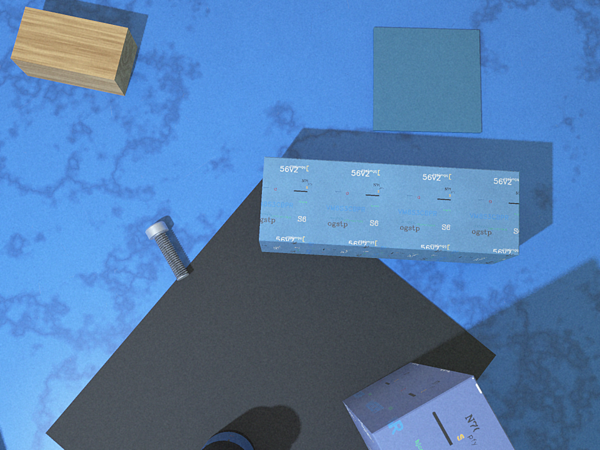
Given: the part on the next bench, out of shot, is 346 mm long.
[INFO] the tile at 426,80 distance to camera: 651 mm
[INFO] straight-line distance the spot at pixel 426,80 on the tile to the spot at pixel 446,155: 71 mm
